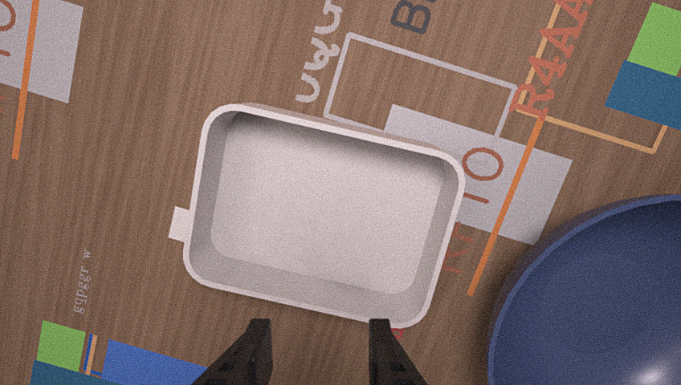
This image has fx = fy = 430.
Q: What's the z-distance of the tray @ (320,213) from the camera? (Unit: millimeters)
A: About 289 mm.
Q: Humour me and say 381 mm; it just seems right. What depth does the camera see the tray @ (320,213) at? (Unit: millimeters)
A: About 289 mm.
